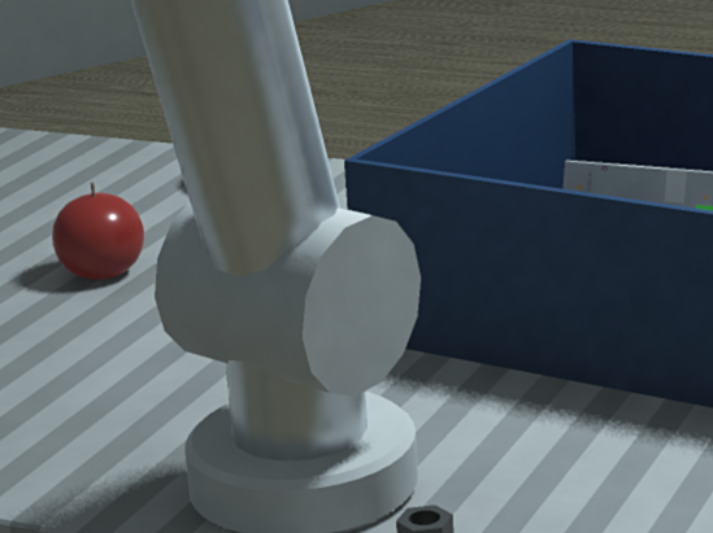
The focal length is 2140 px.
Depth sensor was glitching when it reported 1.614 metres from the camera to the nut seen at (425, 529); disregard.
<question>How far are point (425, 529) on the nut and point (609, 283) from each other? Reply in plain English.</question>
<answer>Taking depth into account, point (425, 529) on the nut and point (609, 283) are 0.226 metres apart.</answer>
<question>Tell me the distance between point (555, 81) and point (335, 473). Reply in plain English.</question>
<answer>Measured in 3D, the distance from point (555, 81) to point (335, 473) is 0.508 metres.</answer>
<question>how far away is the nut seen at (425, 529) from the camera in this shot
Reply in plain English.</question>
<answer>The nut seen at (425, 529) sits 1.089 metres from the camera.</answer>
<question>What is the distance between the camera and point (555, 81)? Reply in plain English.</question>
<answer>The depth of point (555, 81) is 1.528 metres.</answer>
